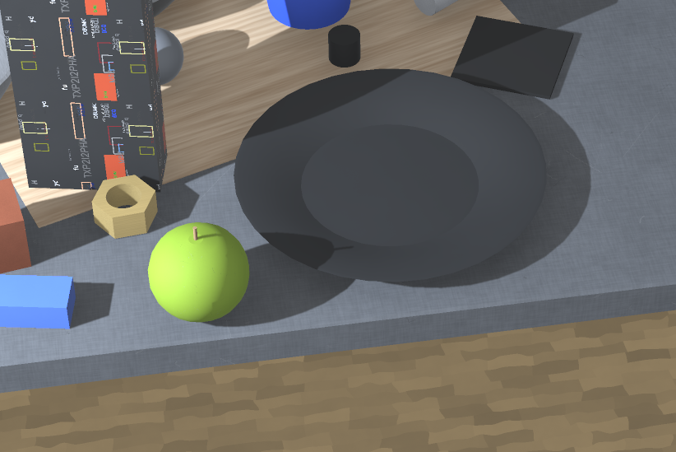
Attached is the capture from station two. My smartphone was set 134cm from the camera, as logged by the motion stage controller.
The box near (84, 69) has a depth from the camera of 145cm.
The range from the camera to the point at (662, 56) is 162cm.
